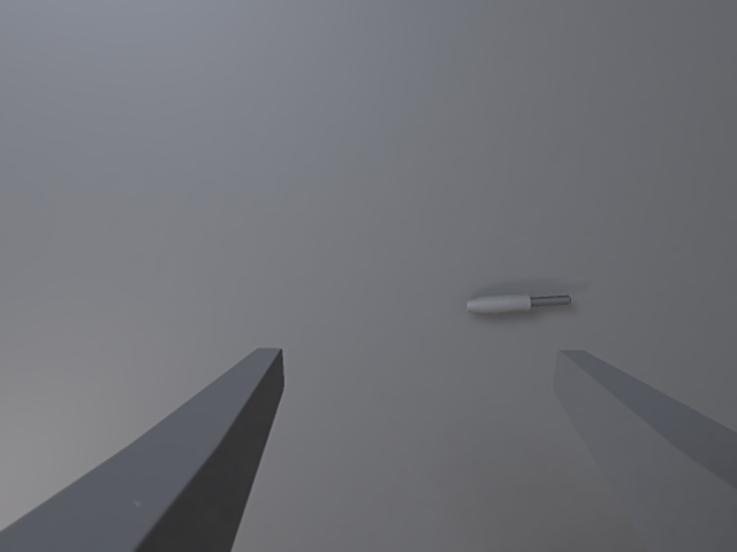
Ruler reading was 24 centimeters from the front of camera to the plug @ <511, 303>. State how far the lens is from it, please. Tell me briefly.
In camera coordinates, the plug @ <511, 303> has a depth of 24 centimeters.
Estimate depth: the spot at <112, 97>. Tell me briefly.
Relative to the camera, the spot at <112, 97> sits at a depth of 22 centimeters.
